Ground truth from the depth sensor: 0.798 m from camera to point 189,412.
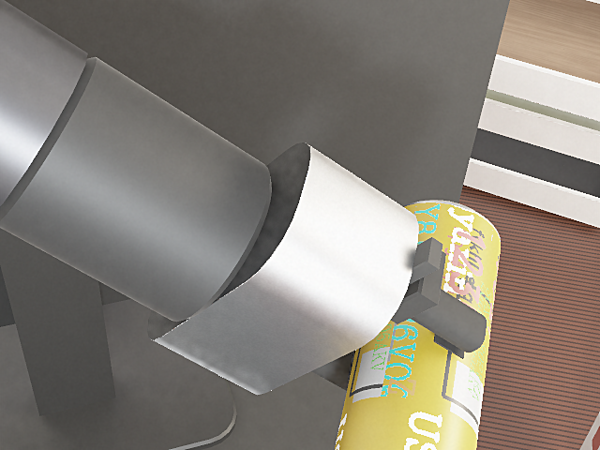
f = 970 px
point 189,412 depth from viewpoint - 0.798 m
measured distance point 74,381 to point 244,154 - 0.433 m
